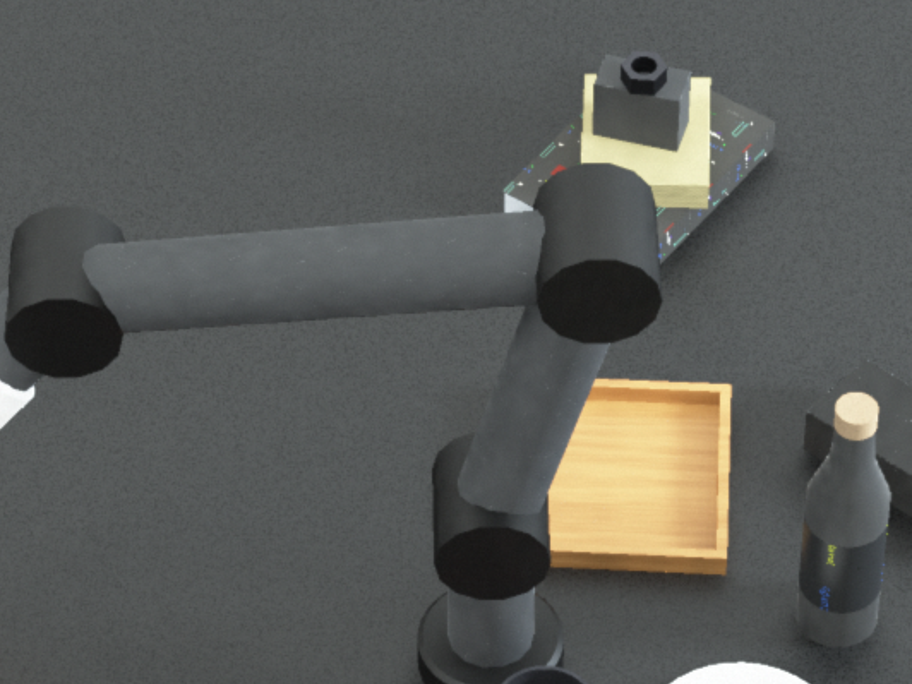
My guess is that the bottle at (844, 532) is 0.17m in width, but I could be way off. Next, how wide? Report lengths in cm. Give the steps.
Depth ≈ 302.0 cm
Edge pixels: (804, 516), (887, 523)
Apparent size = √((887 - 804)² + (523 - 516)²) = 83 px
Focal length ≈ 4220 px
Actual size = depth · apparent size / focal length = 302.0 · 83 / 4220 = 5.9 cm
